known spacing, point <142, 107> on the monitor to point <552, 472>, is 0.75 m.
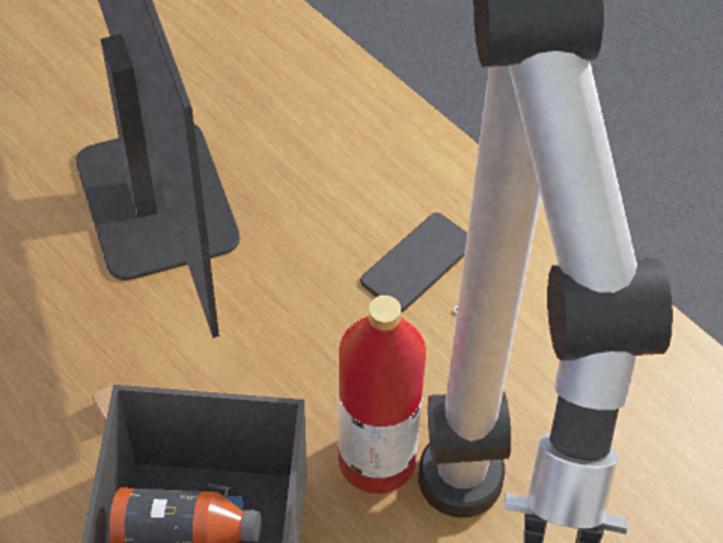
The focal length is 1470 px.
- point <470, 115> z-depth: 2.932 m.
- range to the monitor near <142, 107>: 1.669 m.
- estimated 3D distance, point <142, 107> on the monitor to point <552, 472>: 0.75 m.
